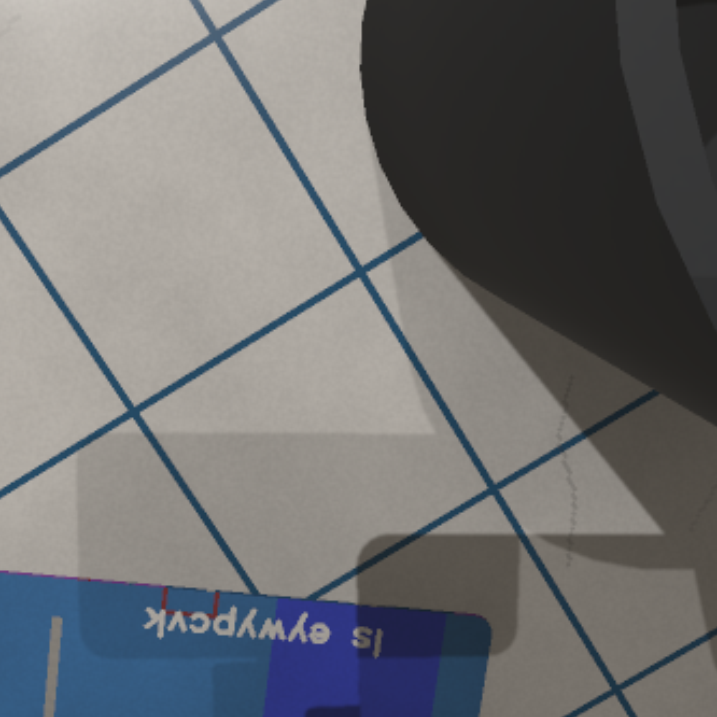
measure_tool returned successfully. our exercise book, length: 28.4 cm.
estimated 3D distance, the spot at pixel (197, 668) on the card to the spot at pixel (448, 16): 11.6 cm
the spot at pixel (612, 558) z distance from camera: 16 cm
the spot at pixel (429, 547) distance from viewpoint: 15.6 cm
